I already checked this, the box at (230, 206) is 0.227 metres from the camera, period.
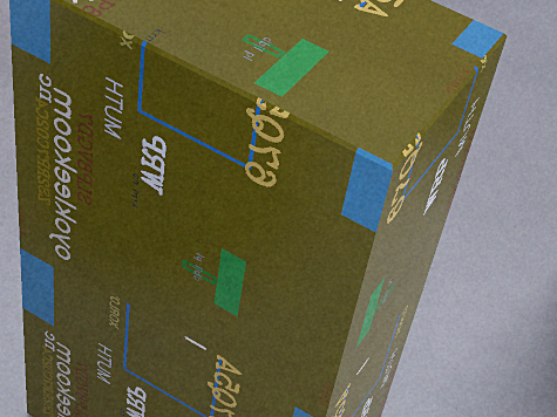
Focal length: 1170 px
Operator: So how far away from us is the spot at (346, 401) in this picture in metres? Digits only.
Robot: 0.264
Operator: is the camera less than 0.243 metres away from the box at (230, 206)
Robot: Yes
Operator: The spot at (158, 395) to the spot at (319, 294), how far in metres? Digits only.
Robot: 0.071
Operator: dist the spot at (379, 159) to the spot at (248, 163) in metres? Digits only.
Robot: 0.029
